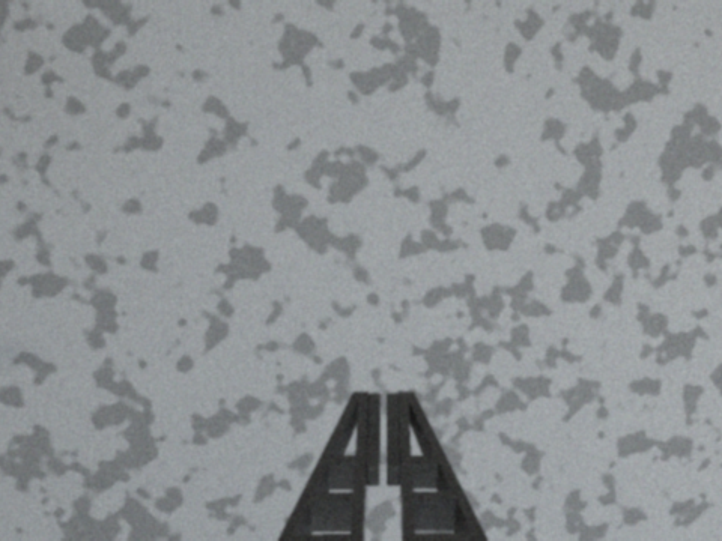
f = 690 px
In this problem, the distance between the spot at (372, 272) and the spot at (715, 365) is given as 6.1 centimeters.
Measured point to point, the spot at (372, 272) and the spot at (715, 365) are 6.1 centimeters apart.
